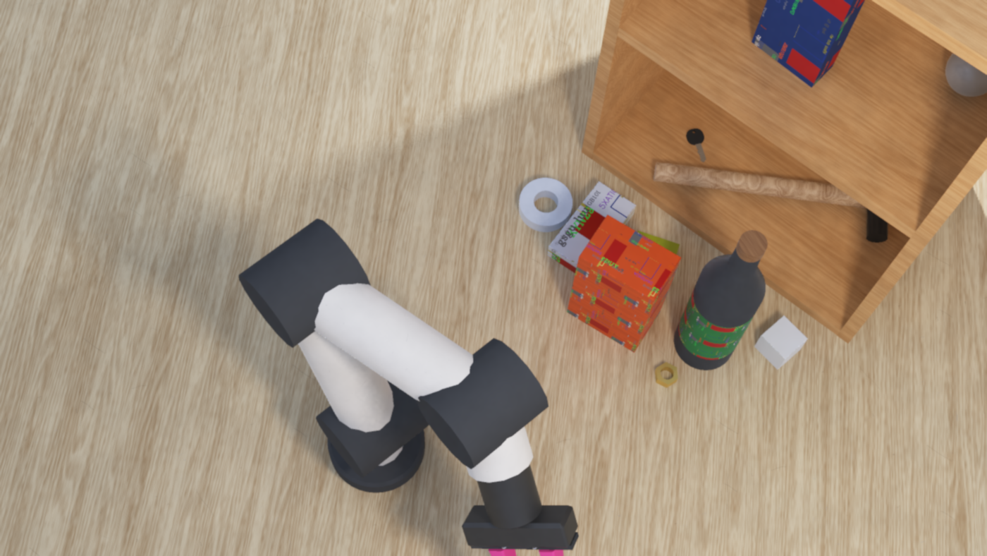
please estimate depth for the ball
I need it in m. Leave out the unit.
1.44

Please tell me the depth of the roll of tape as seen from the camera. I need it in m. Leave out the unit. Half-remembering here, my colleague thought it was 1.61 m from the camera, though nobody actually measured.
1.73

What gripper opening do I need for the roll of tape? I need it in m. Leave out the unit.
0.07

